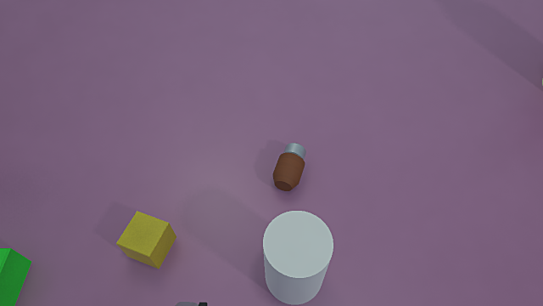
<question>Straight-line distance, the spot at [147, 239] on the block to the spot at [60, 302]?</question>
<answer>7.2 cm</answer>
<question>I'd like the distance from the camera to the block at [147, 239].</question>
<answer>25.1 cm</answer>
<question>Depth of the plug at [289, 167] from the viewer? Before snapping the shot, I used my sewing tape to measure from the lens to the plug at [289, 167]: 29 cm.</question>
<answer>29 cm</answer>
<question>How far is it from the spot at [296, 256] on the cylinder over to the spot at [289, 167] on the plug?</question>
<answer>9.1 cm</answer>
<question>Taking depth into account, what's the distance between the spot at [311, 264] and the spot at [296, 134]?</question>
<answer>14.8 cm</answer>
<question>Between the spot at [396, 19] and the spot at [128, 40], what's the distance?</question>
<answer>29.7 cm</answer>
